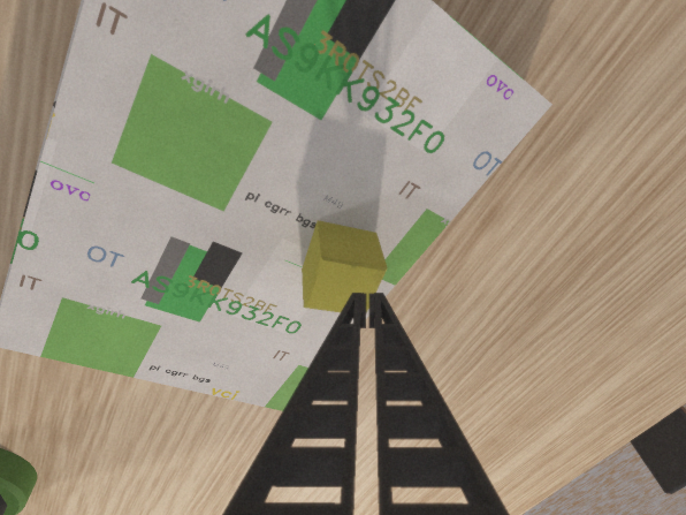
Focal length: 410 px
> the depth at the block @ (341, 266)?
171 millimeters
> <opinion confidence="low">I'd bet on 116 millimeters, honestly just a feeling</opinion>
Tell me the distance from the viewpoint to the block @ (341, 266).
171 millimeters
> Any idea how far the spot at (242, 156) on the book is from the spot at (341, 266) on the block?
60 millimeters
